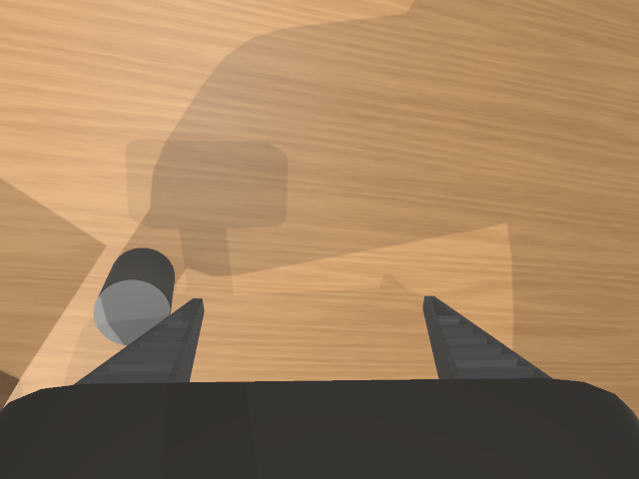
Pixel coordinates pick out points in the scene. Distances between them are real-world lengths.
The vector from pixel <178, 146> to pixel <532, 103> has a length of 13.3 cm.
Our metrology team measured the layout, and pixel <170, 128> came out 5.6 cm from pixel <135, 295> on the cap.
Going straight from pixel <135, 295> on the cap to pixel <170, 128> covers 5.6 cm.
